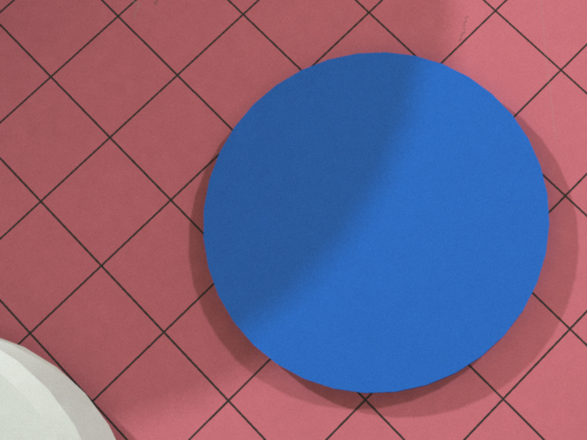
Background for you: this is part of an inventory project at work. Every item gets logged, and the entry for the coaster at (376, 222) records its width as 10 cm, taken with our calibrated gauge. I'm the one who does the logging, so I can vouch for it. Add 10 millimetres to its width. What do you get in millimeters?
That would be 110 millimetres.
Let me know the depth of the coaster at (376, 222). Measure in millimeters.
It's 316 millimetres away.
